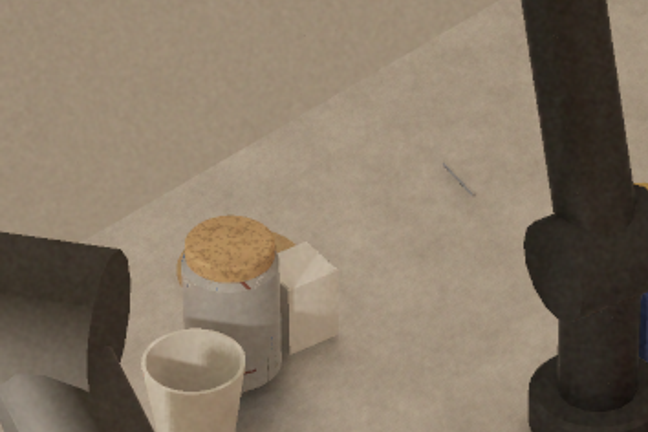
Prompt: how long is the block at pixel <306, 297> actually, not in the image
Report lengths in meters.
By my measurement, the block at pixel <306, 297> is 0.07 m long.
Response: 0.07 m

